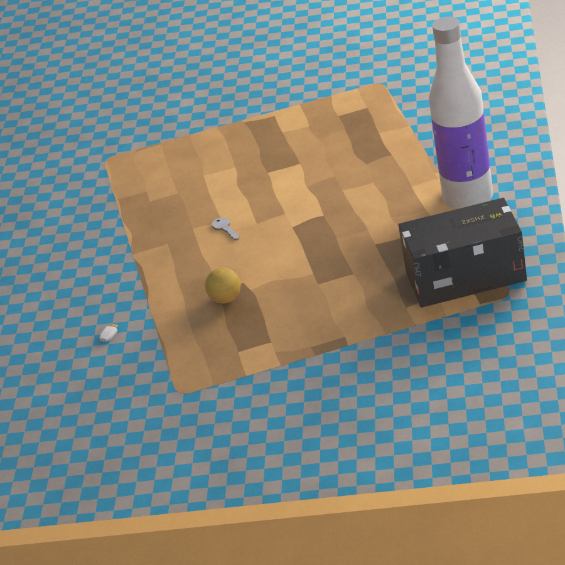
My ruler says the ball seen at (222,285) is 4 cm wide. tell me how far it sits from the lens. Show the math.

True span = 4.0 cm, as given
Edges: (204, 285), (240, 285)
Apparent span = 240 − 204 = 36 px
Focal length ≈ 1700 px
Depth = focal length × true span / apparent span = 1700 × 4.0 / 36 = 188.9 cm
